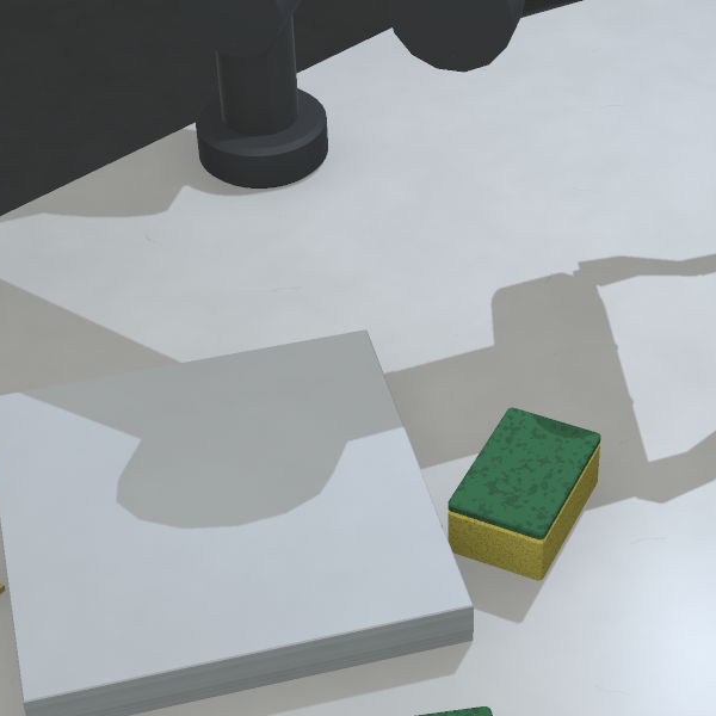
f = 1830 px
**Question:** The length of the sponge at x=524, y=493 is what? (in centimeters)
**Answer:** 9.7 cm.

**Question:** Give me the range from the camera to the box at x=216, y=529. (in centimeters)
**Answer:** 103.2 cm.

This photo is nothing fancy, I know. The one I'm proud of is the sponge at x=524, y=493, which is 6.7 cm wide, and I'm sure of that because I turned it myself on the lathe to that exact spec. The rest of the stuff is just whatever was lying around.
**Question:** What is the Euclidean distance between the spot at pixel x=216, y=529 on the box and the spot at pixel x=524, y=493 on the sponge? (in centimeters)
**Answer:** 17 cm.

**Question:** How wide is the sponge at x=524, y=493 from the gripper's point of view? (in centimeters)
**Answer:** 6.7 cm.

